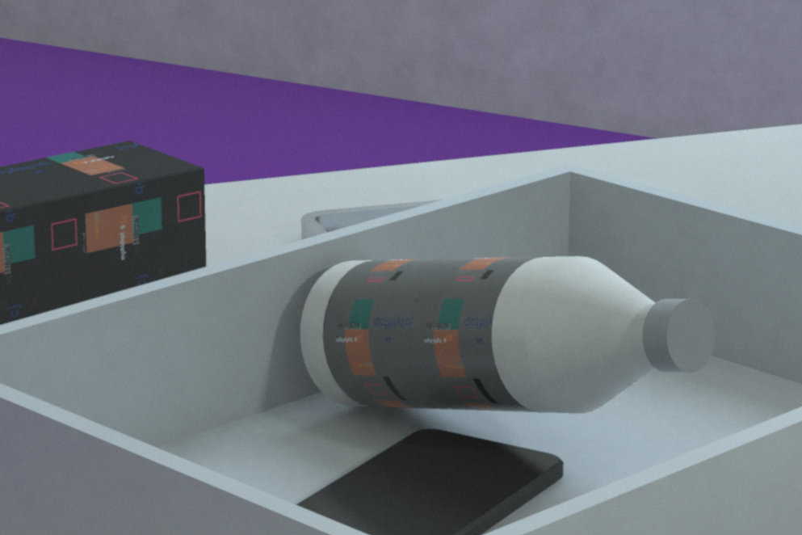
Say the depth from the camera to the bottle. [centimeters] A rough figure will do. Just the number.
119

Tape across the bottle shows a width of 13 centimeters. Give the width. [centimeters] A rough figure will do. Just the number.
13

